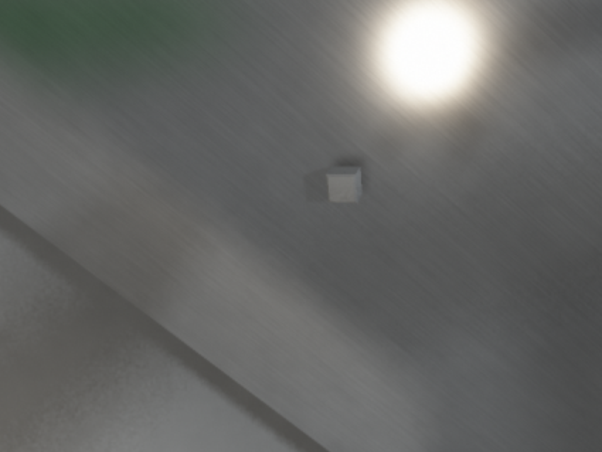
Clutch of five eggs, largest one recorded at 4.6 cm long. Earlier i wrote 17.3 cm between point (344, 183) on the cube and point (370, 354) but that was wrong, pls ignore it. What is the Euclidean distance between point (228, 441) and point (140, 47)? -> approx. 58.4 cm
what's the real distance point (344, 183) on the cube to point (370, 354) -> approx. 15.3 cm
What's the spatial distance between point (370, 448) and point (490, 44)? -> approx. 34.3 cm
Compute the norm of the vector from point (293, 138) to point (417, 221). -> approx. 9.8 cm
